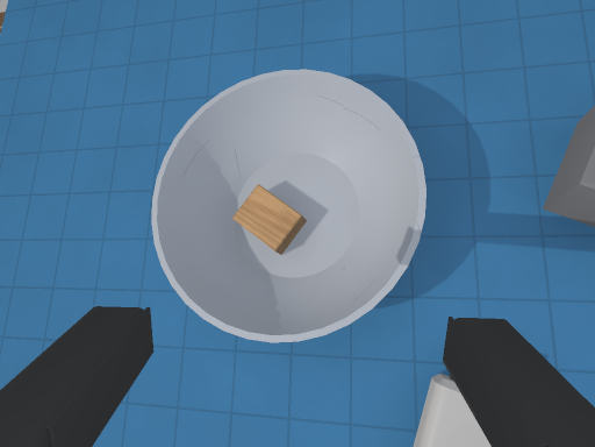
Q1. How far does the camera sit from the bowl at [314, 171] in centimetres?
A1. The bowl at [314, 171] sits about 21 centimetres away.

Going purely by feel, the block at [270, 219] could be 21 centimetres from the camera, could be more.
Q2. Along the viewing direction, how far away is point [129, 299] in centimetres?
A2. Around 22 centimetres.

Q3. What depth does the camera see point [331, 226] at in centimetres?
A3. It's 20 centimetres away.

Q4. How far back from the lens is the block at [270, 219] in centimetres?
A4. 20 centimetres.

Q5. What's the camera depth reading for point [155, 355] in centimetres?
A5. Depth: 21 centimetres.

